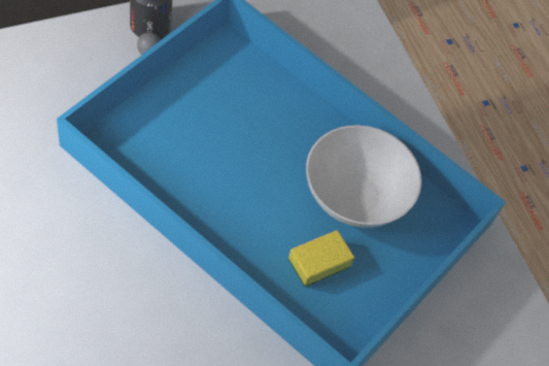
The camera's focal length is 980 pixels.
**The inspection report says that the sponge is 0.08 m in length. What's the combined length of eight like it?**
0.64 m.

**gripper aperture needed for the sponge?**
0.05 m.

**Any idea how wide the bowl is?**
0.16 m.

